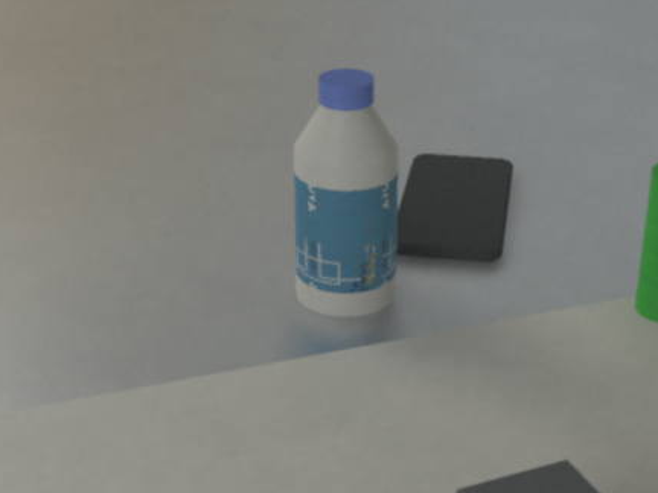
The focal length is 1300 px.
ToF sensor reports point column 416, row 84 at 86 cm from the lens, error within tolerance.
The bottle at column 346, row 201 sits 56.5 cm from the camera.
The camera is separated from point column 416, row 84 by 86 cm.
